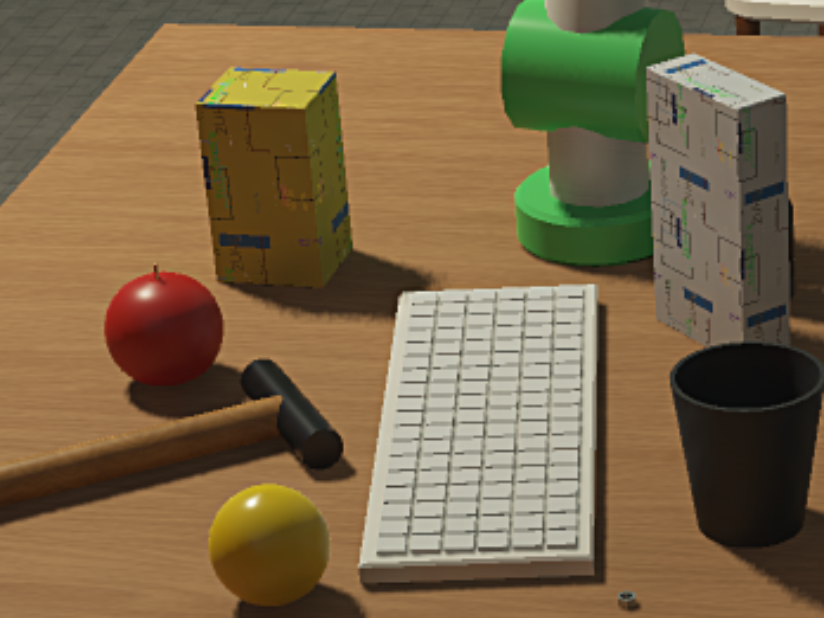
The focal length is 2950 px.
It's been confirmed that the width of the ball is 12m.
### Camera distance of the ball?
The ball sits about 1.58m away.

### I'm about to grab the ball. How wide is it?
About 0.06m, going by the photo. Is 12m a typo?

